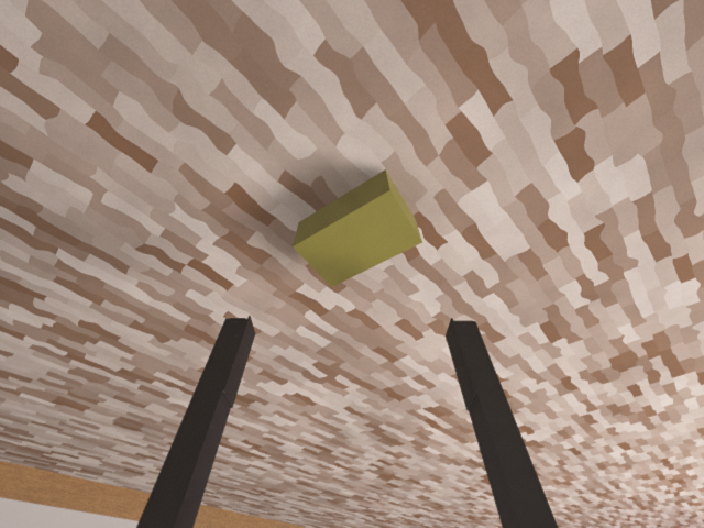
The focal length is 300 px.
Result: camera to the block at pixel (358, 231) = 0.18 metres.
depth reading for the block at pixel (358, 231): 0.18 metres
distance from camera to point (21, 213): 0.204 metres
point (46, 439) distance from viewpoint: 0.434 metres
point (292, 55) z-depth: 0.149 metres
